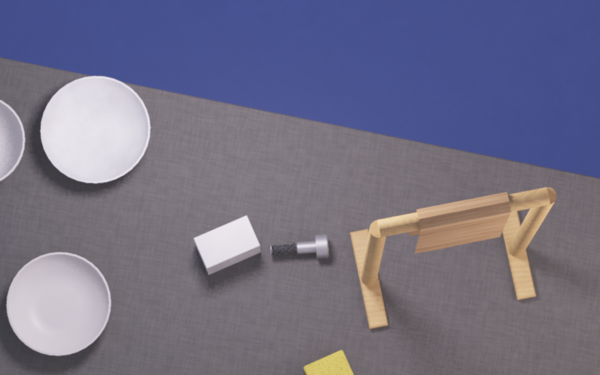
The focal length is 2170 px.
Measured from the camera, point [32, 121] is 3.57 m away.
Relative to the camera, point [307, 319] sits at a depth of 3.5 m.
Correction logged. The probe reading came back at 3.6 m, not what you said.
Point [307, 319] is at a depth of 3.6 m.
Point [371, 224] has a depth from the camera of 3.14 m.
